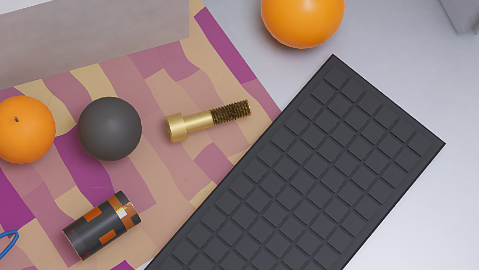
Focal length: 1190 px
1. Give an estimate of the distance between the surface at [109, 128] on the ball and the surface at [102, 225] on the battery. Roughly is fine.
8 centimetres
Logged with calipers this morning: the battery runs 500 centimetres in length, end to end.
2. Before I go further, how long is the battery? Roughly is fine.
It looks closer to 6 centimetres, so I'd double-check that 500 centimetres.
